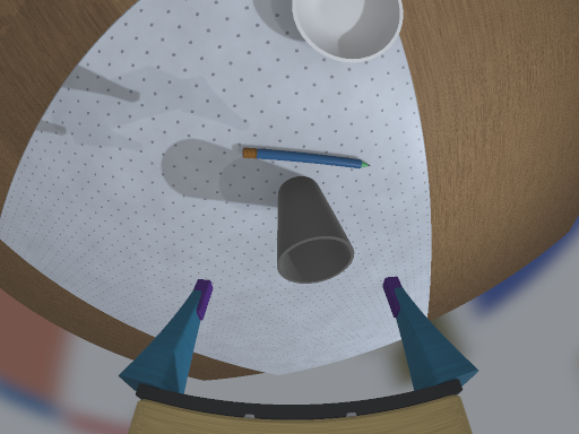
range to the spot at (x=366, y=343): 77 cm
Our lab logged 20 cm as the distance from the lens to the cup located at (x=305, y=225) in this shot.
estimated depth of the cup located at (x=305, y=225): 20 cm
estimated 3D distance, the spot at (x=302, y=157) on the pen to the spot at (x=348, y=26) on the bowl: 13 cm
